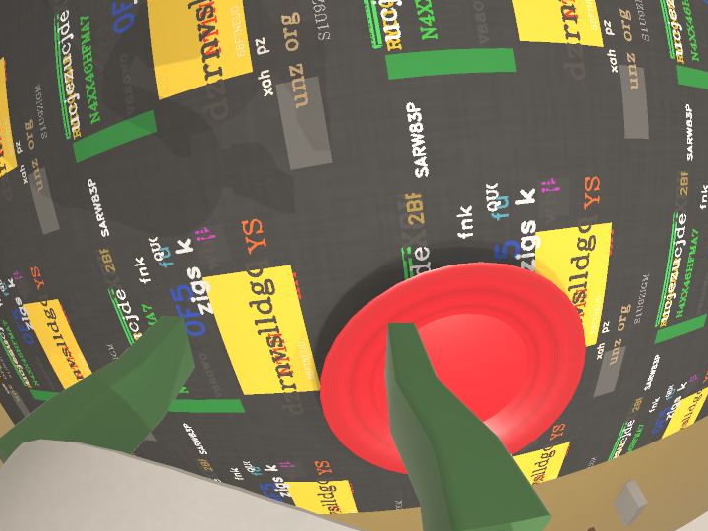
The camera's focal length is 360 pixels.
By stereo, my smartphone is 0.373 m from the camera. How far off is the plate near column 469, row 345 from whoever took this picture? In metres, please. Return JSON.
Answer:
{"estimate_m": 0.247}
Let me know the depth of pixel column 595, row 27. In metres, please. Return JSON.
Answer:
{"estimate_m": 0.166}
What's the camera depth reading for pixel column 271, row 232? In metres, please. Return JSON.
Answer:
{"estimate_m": 0.225}
